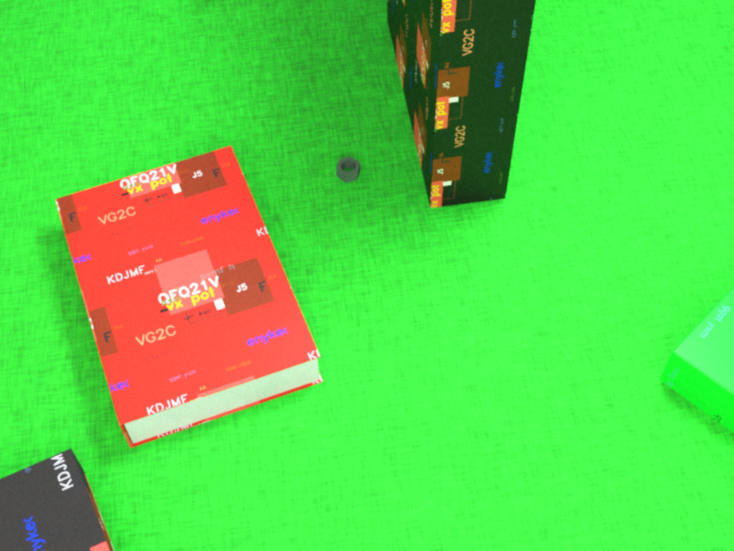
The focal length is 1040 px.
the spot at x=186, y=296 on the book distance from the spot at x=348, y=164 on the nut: 172mm
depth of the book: 673mm
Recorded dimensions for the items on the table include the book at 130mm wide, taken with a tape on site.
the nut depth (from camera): 780mm
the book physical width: 130mm
